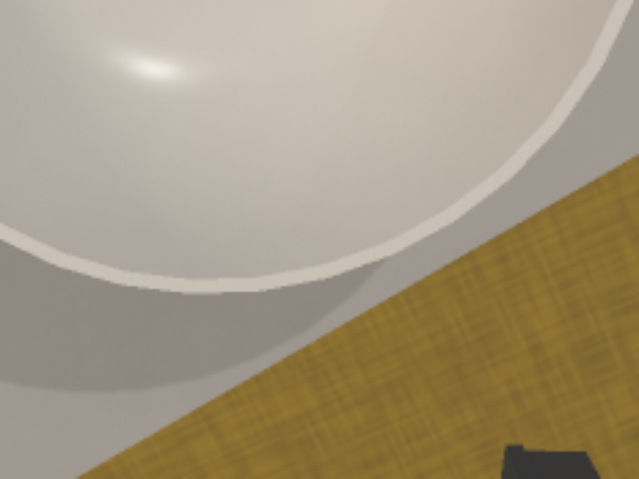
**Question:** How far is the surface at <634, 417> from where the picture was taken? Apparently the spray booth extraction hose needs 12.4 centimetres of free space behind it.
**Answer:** It's about 40.9 centimetres away.

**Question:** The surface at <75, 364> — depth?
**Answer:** It's about 38.2 centimetres away.

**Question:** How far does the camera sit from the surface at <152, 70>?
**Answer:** Looks like 34.5 centimetres.

